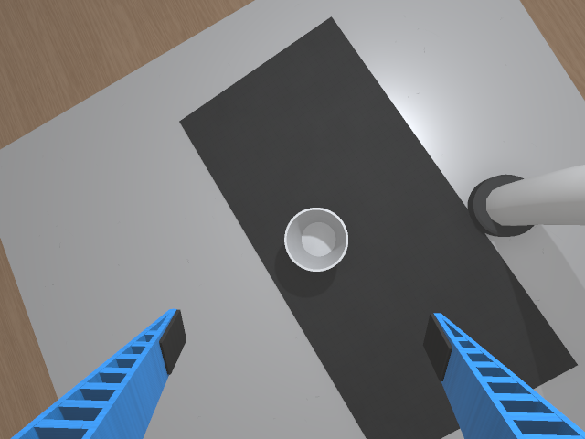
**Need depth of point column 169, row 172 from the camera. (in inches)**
20.6 inches

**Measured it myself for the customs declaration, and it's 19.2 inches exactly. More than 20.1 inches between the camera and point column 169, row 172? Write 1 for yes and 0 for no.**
0

